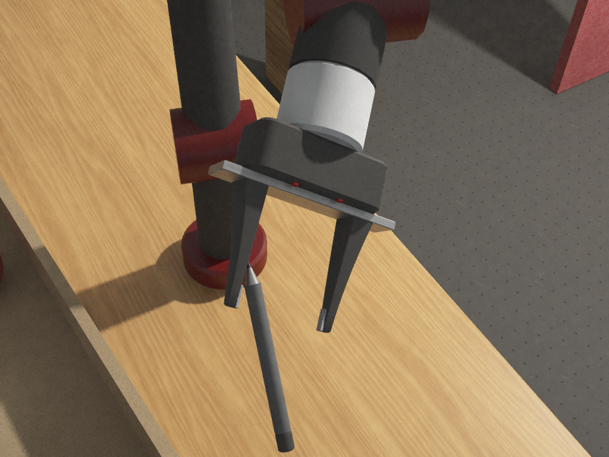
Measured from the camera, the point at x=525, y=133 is 82 inches away.
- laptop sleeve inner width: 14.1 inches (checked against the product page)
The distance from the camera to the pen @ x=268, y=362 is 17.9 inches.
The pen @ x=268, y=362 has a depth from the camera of 17.9 inches.
